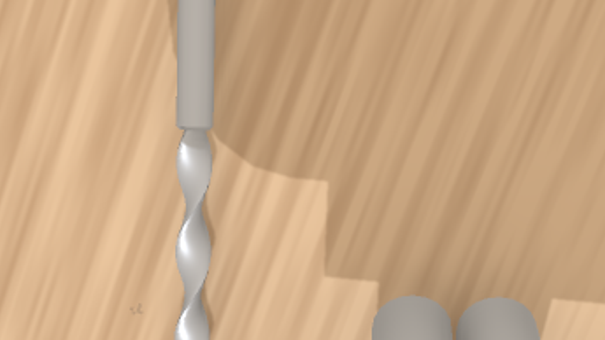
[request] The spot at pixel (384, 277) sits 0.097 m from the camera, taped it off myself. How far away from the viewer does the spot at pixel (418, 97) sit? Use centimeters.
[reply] 9.5 centimeters.
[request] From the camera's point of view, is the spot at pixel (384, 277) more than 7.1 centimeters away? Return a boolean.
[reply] true
